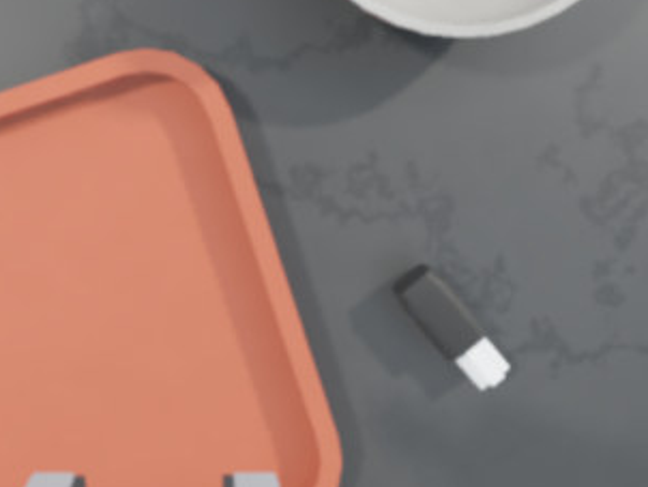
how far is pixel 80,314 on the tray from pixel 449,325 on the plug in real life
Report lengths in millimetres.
~122 mm
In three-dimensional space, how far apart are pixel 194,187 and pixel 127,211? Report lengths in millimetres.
~24 mm
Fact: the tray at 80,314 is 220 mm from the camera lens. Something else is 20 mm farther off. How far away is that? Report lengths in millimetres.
240 mm
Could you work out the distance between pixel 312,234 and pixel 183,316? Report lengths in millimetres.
~57 mm
